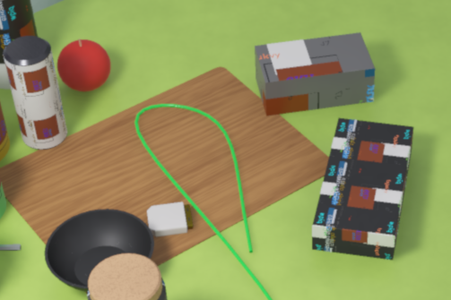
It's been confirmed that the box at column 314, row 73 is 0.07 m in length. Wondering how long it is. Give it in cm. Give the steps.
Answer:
Real size = 7.0 cm (given)
No estimate is needed, so the answer is 7.0 cm.
